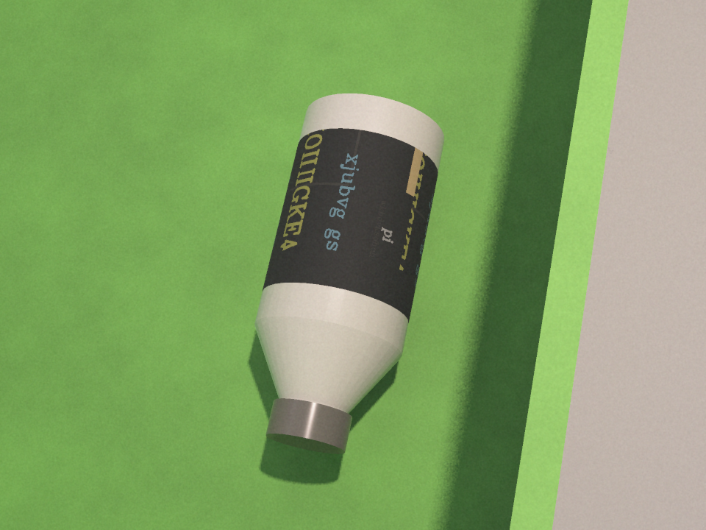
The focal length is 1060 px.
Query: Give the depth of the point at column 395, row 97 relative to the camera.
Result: 466 millimetres.
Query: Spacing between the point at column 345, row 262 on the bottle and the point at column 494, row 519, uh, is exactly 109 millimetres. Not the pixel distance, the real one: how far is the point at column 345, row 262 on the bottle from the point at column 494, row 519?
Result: 109 millimetres.
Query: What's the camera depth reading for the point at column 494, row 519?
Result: 385 millimetres.
